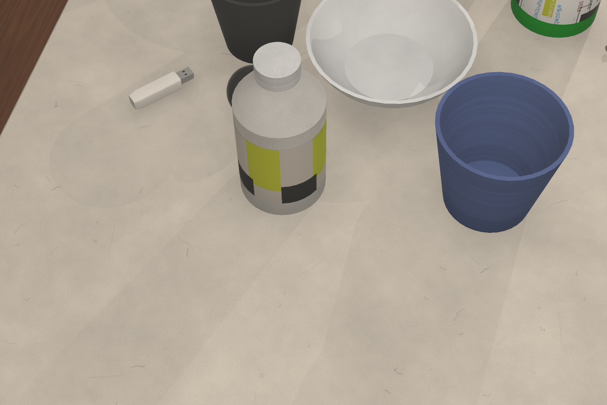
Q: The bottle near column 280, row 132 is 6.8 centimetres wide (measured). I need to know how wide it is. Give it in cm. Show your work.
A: True size = 6.8 cm (your figure)
So the width is 6.8 cm.
